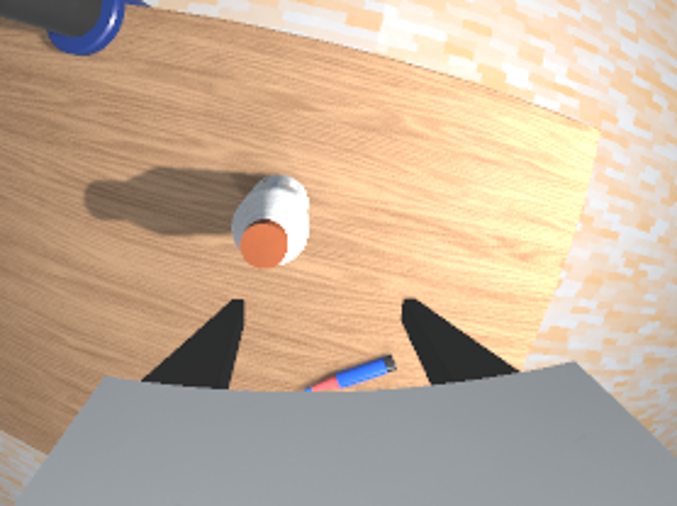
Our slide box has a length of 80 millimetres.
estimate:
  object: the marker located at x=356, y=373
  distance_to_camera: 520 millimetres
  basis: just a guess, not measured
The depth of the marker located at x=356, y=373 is 434 millimetres.
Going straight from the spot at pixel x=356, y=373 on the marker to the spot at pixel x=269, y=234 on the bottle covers 238 millimetres.
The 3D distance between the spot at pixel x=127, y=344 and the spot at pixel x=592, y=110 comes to 1361 millimetres.
